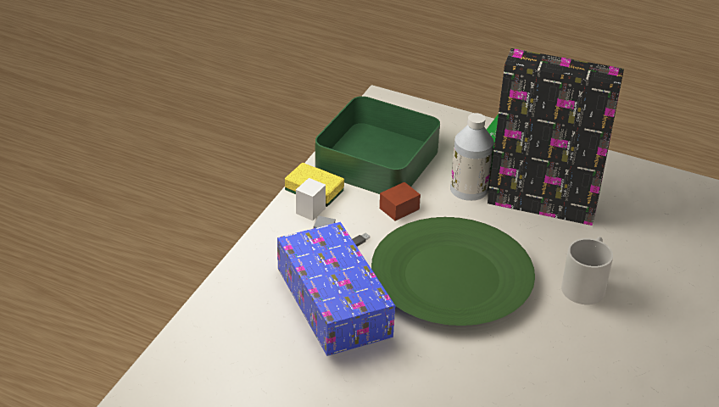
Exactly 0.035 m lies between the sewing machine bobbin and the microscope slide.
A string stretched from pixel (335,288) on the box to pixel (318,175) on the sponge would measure 0.34 m.
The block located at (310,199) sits 2.02 m from the camera.
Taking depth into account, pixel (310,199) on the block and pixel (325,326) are 0.32 m apart.
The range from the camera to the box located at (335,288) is 1.81 m.
